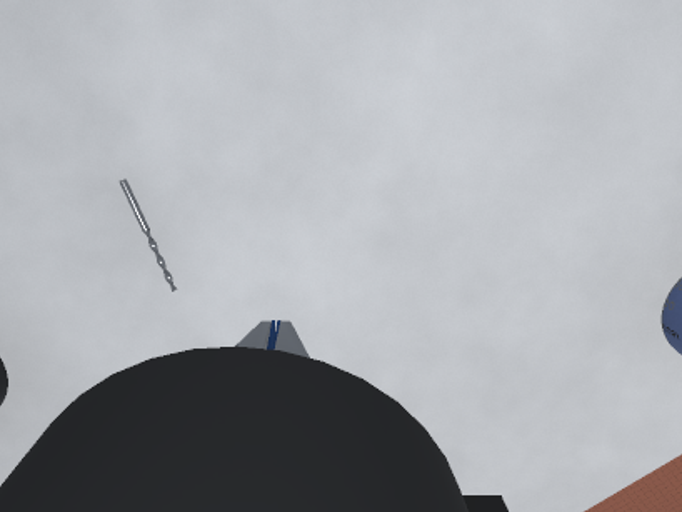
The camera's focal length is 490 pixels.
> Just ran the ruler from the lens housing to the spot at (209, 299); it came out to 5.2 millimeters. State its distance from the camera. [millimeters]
Roughly 234 millimeters. The 5.2 millimeters figure must have the wrong number or unit.
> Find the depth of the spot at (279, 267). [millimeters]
Roughly 230 millimeters from the viewpoint.
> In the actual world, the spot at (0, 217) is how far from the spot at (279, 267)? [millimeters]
Looks like 132 millimeters.
